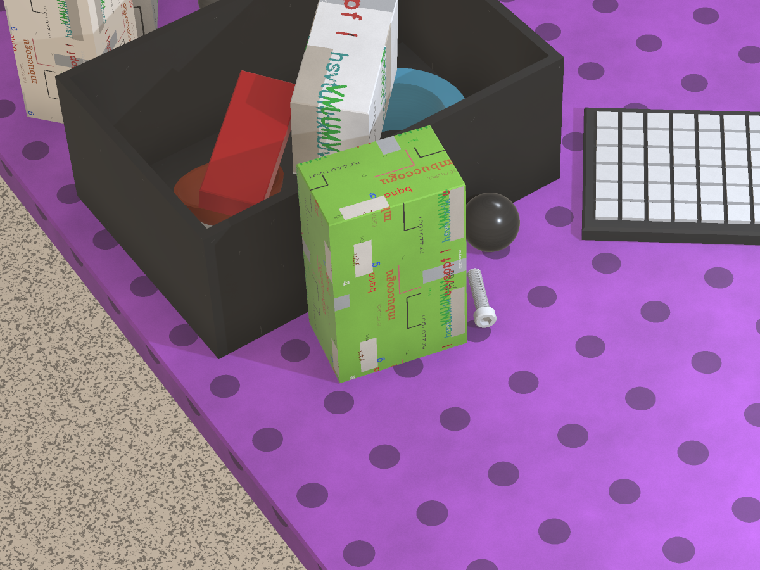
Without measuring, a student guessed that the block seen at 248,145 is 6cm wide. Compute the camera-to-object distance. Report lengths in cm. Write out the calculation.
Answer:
Physical size ≈ 4.7 cm
Edges: (217, 136), (281, 157)
Size in the image = √((281 − 217)² + (157 − 136)²) = 67 px
Focal length ≈ 2250 px
Depth = focal length × physical size ÷ size in the image = 2250 × 4.7 ÷ 67 = 157.8 cm
